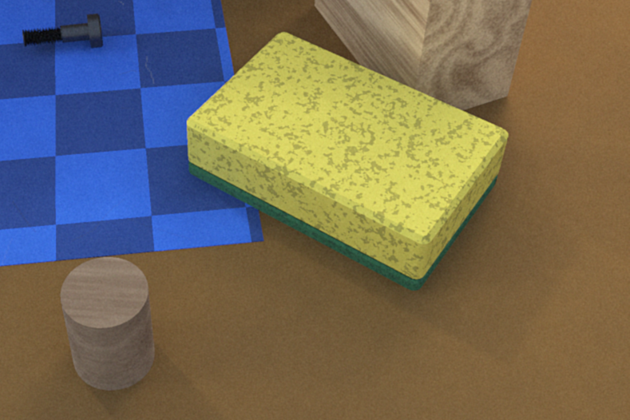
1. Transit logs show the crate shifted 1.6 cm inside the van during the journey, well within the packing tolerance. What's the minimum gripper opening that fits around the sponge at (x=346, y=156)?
7.2 cm
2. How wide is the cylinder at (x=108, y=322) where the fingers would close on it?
2.6 cm
